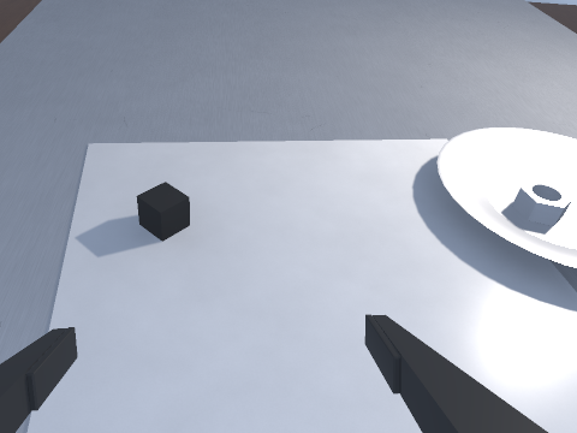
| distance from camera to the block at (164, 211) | 313 mm |
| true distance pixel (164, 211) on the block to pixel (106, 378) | 108 mm |
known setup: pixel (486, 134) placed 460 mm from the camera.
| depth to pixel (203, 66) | 562 mm |
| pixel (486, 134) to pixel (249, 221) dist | 241 mm |
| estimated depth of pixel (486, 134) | 460 mm |
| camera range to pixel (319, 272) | 323 mm |
